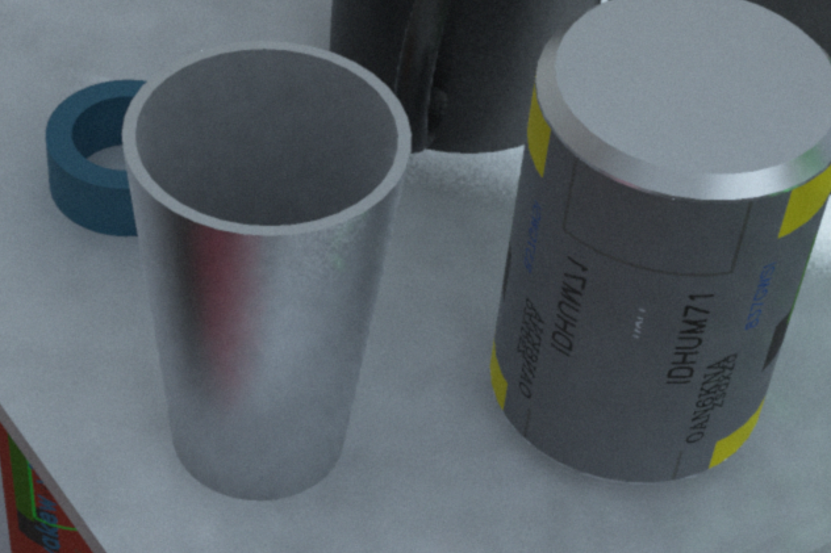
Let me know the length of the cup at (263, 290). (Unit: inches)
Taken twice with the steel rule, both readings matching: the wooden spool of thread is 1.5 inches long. 4.5 inches
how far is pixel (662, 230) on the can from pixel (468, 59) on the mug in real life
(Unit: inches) 5.7 inches
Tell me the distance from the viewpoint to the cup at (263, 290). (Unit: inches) 18.2 inches
